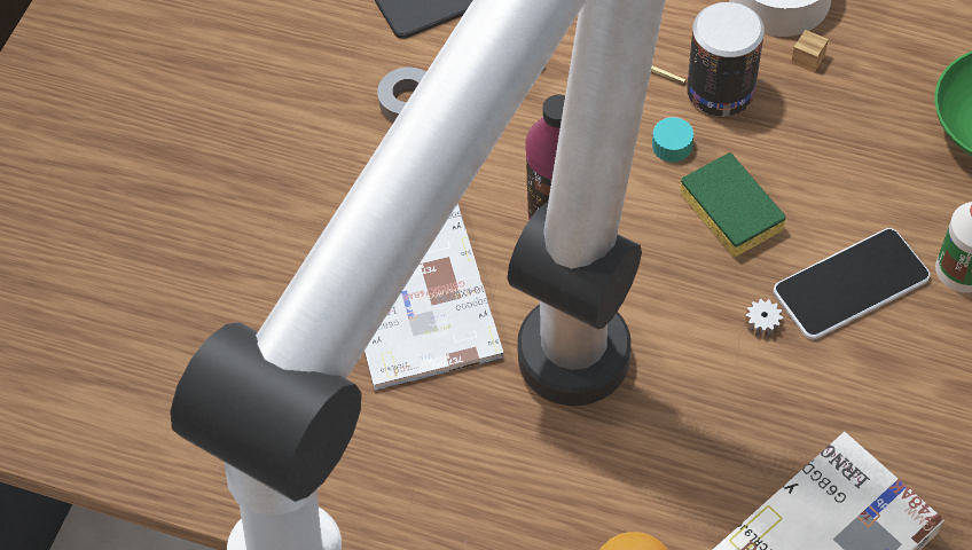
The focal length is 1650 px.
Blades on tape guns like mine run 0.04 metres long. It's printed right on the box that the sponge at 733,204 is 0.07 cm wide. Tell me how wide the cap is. About 0.04 metres
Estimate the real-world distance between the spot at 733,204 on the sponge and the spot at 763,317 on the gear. About 0.13 metres
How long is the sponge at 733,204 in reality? About 0.1 metres
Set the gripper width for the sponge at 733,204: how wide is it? I think there's been a mix-up: it looks like 0.07 metres, not 0.07 cm.
